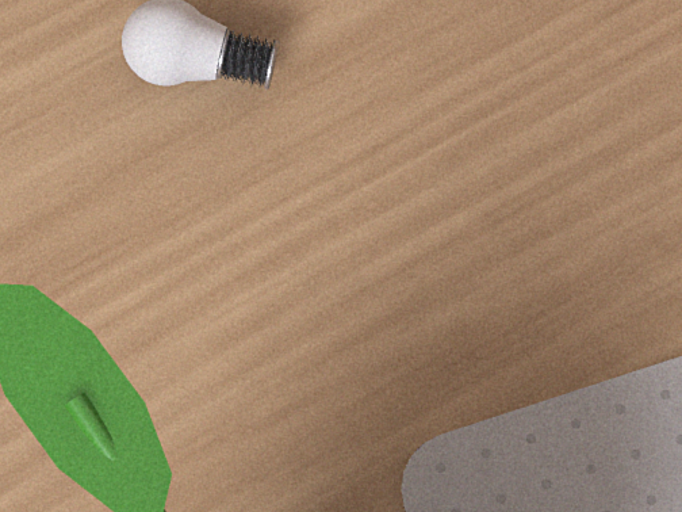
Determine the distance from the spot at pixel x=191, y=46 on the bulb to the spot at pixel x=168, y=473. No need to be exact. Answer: As the crow flies, the spot at pixel x=191, y=46 on the bulb to the spot at pixel x=168, y=473 is 17 centimeters.
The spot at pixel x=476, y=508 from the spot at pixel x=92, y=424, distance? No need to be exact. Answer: In the real scene, the spot at pixel x=476, y=508 and the spot at pixel x=92, y=424 are separated by 17 centimeters, point to point.
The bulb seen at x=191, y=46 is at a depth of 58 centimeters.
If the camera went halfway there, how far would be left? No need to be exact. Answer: It works out to 29 centimeters.
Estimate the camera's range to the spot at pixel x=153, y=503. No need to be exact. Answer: The distance between the lens and the spot at pixel x=153, y=503 is 42 centimeters.
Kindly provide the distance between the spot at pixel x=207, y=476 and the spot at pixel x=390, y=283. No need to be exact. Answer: From the spot at pixel x=207, y=476 to the spot at pixel x=390, y=283 it is 6 centimeters.
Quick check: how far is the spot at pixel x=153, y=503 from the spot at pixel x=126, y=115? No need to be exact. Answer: In the real scene, the spot at pixel x=153, y=503 and the spot at pixel x=126, y=115 are separated by 19 centimeters, point to point.
